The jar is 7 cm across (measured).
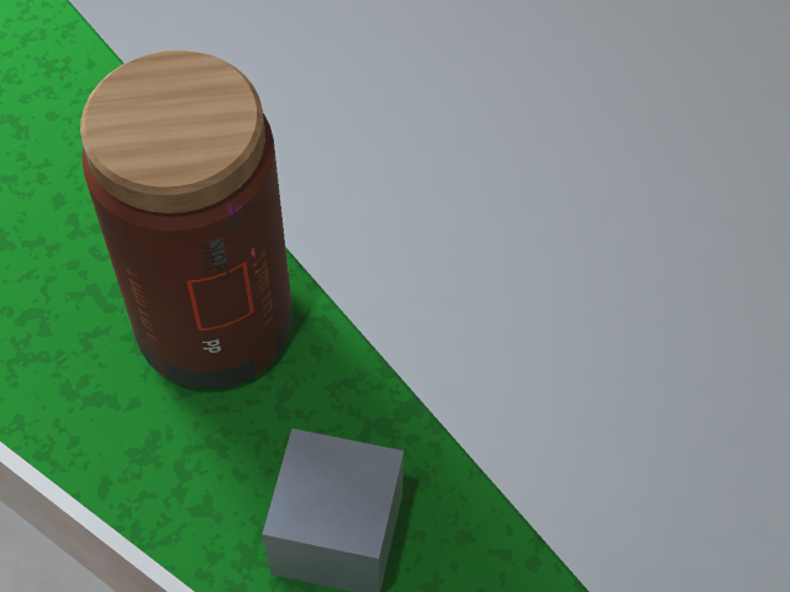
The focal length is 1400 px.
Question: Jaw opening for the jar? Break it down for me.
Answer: Actual size = 7.0 cm (your figure)
Answer: 7.0 cm
